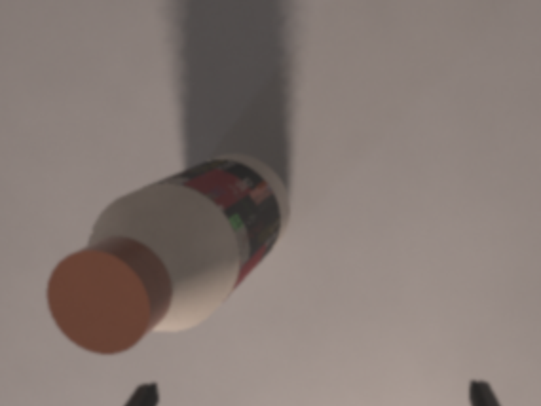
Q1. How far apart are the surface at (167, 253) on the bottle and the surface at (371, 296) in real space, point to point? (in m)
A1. About 0.113 meters.

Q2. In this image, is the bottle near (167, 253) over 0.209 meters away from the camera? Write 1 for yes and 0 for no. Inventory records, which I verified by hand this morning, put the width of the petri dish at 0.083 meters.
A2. 0.

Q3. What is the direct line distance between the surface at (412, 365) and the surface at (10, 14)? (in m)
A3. About 0.236 meters.

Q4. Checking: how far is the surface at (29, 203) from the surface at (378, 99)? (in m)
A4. About 0.173 meters.

